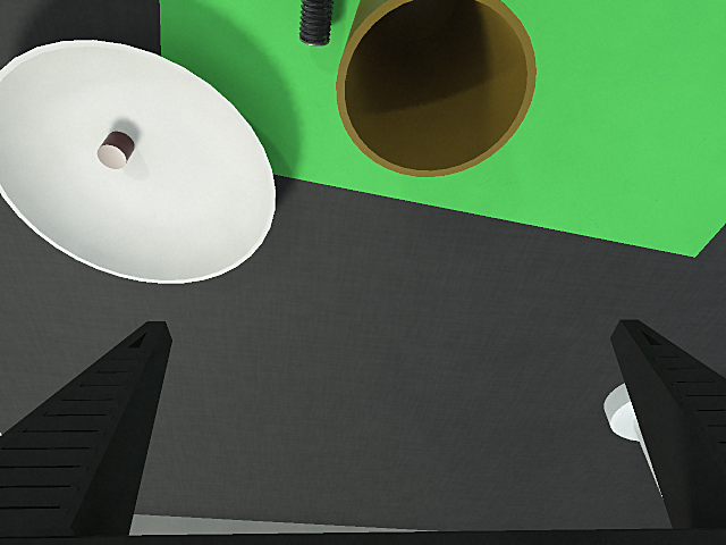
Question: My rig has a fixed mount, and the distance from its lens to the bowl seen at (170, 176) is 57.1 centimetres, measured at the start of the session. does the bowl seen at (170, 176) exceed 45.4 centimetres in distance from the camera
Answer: yes

